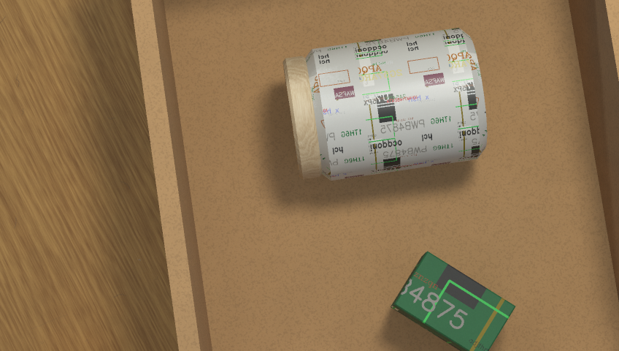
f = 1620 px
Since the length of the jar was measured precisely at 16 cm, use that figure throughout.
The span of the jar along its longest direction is 16 cm.
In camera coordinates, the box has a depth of 136 cm.
